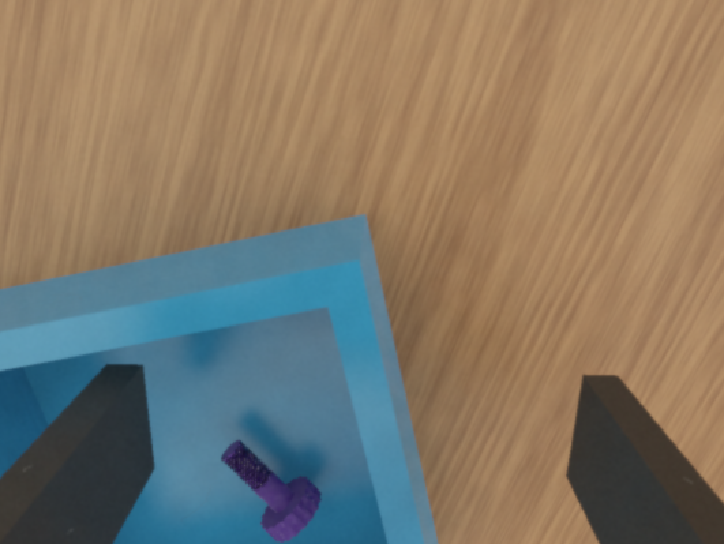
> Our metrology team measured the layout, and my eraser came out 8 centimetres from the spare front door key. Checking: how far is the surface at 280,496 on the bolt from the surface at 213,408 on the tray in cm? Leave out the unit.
2.5
